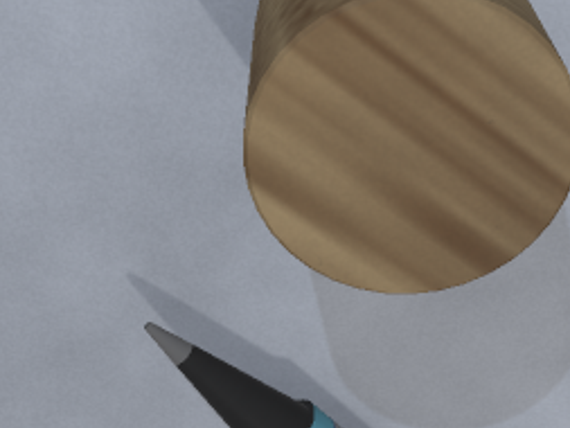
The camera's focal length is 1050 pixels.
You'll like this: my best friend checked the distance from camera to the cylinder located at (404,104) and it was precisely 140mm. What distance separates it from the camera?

140mm.

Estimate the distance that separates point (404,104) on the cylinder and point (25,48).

Roughly 76mm.

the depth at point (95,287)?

Roughly 209mm.

